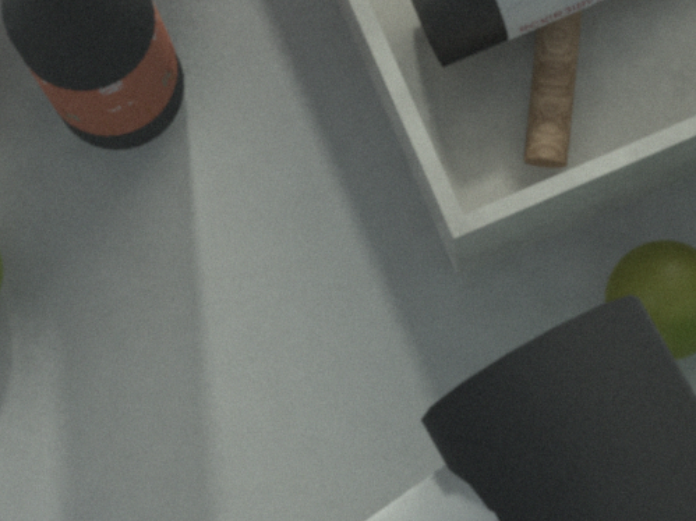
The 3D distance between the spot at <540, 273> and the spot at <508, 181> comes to 6 cm.
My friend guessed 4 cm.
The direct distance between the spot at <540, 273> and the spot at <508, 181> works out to 6 cm.
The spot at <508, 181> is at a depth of 183 cm.
